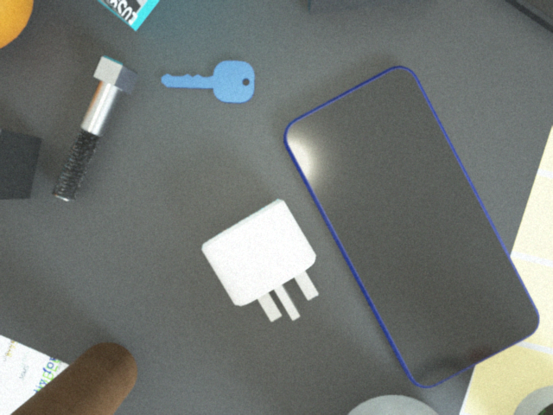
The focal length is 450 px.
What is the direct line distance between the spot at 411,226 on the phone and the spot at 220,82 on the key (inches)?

4.9

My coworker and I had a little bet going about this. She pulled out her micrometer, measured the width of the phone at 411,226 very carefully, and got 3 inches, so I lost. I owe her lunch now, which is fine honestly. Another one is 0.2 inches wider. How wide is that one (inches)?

3.2

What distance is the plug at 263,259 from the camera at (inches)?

8.2

